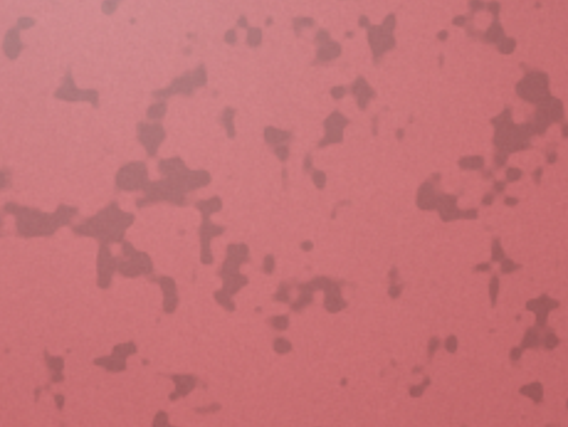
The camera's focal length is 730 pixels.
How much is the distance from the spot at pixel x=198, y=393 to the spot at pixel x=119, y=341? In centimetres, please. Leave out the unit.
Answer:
1.4
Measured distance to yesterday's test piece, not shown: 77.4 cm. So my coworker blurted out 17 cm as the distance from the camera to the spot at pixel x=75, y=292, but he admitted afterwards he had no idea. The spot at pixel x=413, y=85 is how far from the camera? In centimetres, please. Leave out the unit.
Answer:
10.3
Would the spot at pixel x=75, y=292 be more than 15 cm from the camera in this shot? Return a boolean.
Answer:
false
